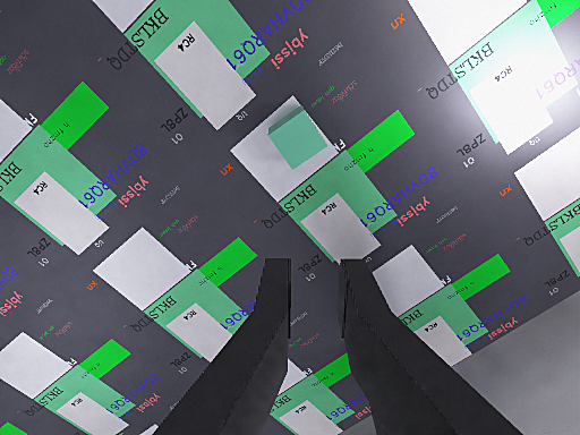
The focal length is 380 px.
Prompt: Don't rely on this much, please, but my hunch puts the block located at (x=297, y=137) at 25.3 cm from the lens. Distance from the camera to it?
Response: 34.7 cm

